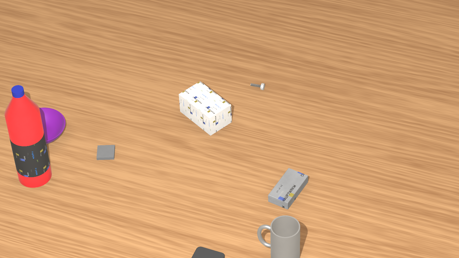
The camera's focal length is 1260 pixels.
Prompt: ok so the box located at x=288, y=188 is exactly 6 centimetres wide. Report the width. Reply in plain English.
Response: 6 centimetres, going by the figure you gave.

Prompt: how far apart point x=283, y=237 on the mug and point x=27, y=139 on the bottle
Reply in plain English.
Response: I get 66 centimetres.

